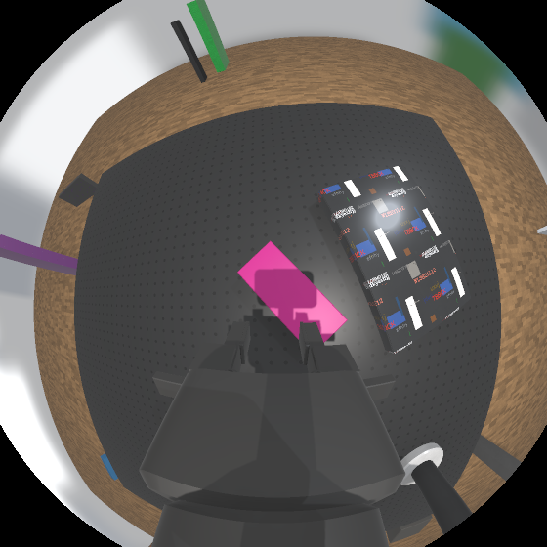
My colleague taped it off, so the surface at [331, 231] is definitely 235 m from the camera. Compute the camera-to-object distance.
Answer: 235 m can't be right. It looks like about 235 mm.
